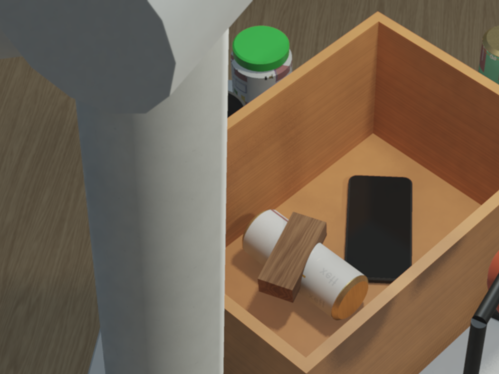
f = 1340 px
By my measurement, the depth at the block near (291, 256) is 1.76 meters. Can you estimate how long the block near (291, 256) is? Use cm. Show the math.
Distance from the camera = 176.0 cm (from the question)
Edge pixels: (272, 295), (311, 217)
Apparent span = sqrt((311 - 272)^2 + (295 - 217)^2) = 87 px
True span = distance from the camera * apparent span / focal length = 176.0 * 87 / 1340 = 11.4 cm
